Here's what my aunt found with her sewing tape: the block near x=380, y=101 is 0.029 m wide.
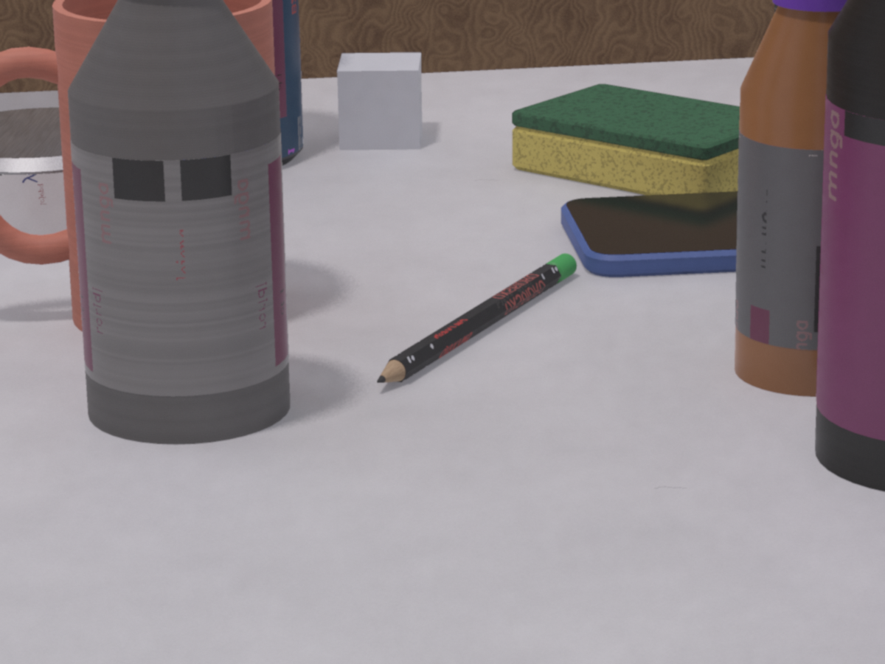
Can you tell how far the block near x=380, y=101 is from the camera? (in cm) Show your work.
True span = 2.9 cm (given)
Edges: (338, 101), (421, 100)
Span in pixels = sqrt((421 - 338)^2 + (101 - 100)^2) = 83 px
Focal length: about 2620 px
Depth = focal length * true span / span in pixels = 2620 * 2.9 / 83 = 91.5 cm
